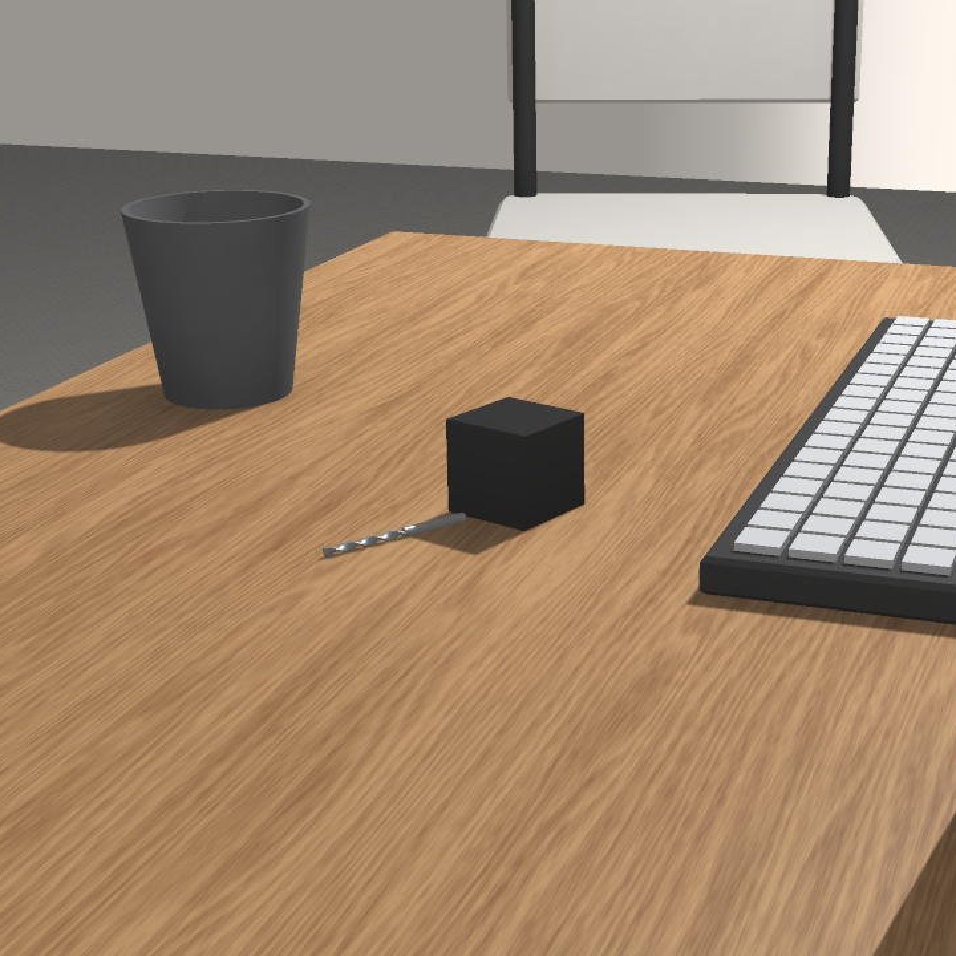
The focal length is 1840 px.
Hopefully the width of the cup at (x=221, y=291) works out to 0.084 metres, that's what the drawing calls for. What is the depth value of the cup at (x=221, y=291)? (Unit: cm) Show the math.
Real size ~ 7.0 cm
Edges: (142, 299), (300, 299)
Size in pixels = 300 - 142 = 158 px
Depth = focal length * real size / size in pixels = 1840 * 7.0 / 158 = 81.5 cm
